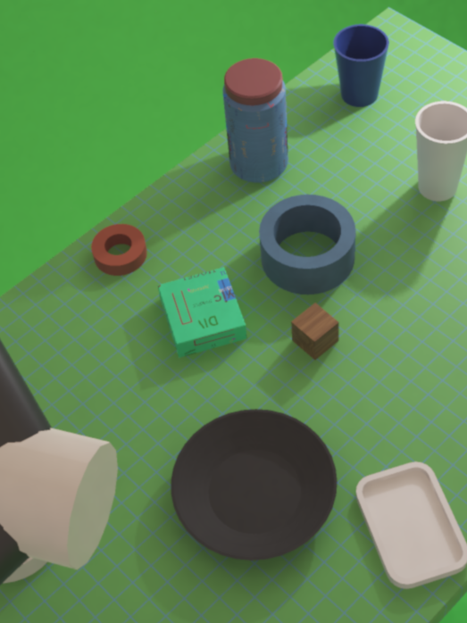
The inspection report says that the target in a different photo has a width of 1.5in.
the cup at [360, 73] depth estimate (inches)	54.3
